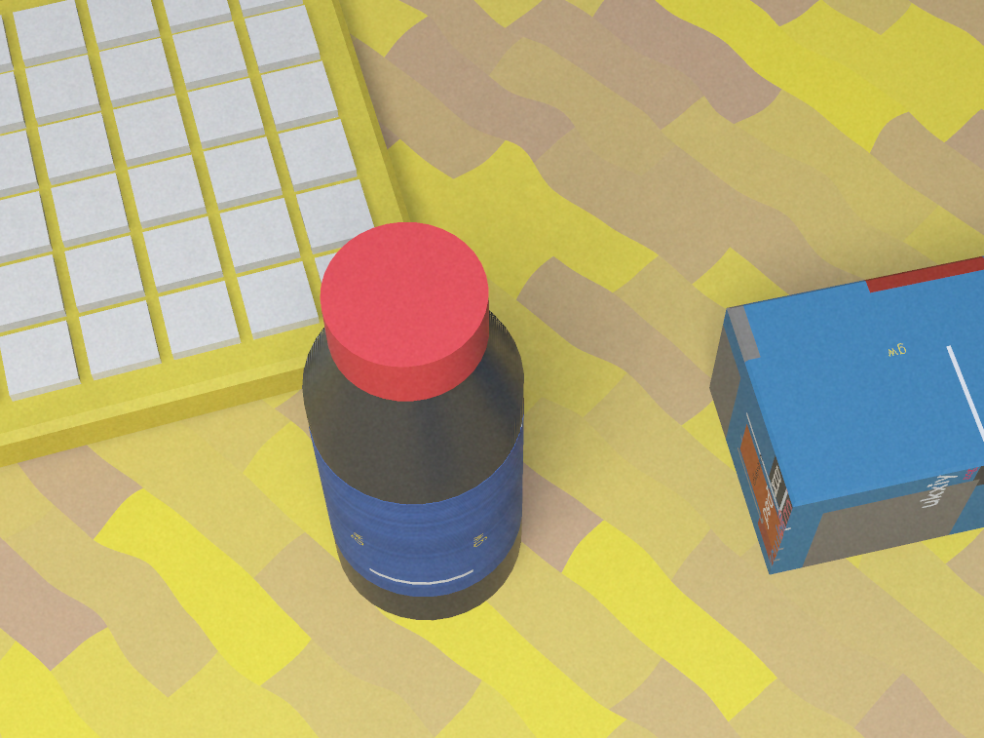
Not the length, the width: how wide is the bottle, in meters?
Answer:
0.041 m
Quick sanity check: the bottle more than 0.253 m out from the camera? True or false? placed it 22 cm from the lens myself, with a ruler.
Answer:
false
